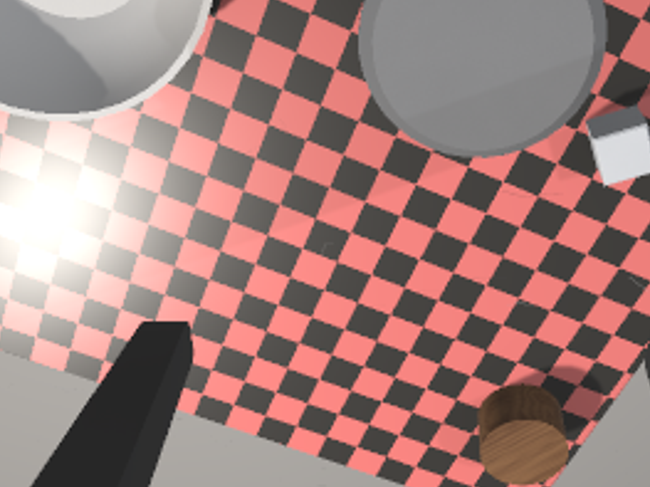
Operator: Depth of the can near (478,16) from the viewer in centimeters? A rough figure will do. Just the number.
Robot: 22
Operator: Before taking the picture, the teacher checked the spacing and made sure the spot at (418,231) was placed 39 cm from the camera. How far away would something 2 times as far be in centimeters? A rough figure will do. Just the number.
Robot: 78
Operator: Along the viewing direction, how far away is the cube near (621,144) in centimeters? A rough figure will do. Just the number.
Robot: 33
